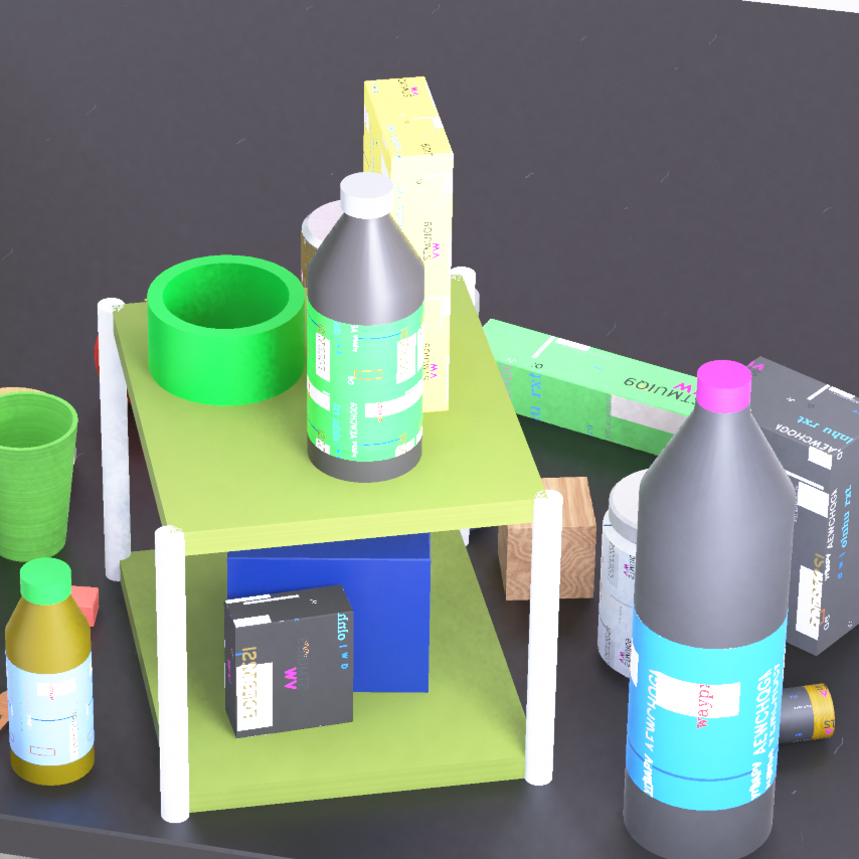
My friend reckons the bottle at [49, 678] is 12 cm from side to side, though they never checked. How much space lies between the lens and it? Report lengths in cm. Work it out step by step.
Physical span ≈ 4.9 cm
Endpoints: (7, 673), (91, 669)
Span in the image = sqrt((91 - 7)^2 + (673 - 669)^2) = 84 px
Focal length ≈ 4480 px
Depth = focal length * physical span / span in the image = 4480 * 4.9 / 84 = 261.3 cm
